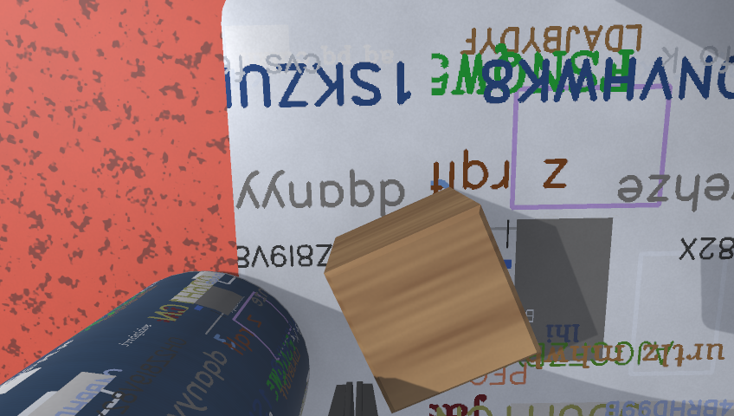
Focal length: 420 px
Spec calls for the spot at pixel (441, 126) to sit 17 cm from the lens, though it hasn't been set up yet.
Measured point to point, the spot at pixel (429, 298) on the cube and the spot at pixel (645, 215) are 9.5 cm apart.
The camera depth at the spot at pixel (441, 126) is 14.4 cm.
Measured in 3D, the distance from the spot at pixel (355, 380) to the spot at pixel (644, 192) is 12.5 cm.
